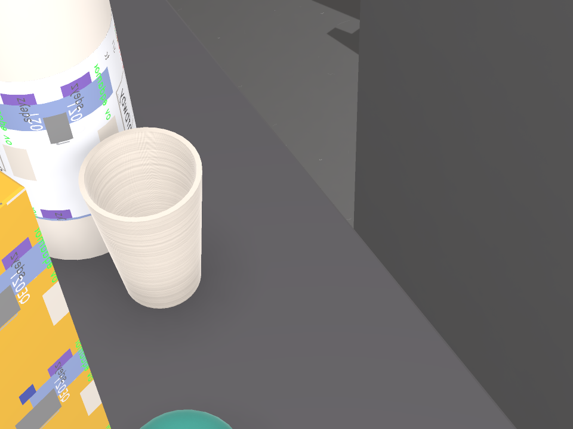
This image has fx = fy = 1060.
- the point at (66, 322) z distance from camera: 35.8 cm
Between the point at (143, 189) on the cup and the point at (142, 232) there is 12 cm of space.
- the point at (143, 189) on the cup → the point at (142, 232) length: 12 cm
